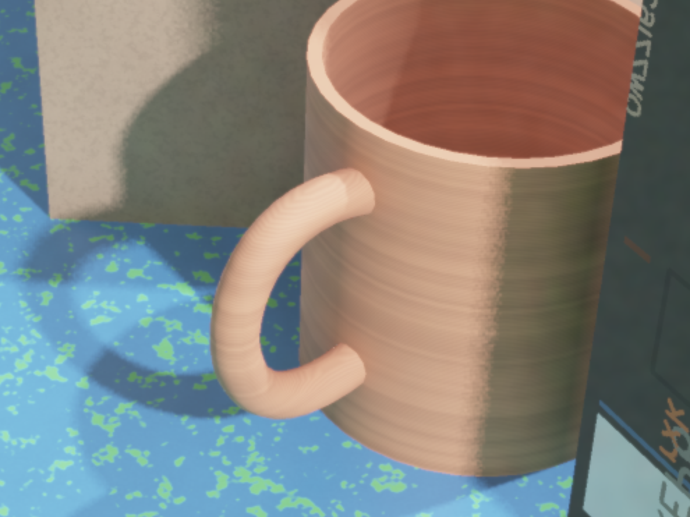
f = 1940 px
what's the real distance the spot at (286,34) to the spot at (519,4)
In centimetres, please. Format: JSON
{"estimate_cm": 5.6}
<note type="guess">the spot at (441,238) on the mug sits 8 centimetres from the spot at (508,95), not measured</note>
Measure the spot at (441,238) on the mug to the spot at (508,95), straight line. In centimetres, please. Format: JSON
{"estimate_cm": 7.7}
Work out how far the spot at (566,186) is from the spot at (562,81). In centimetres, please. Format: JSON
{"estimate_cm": 7.2}
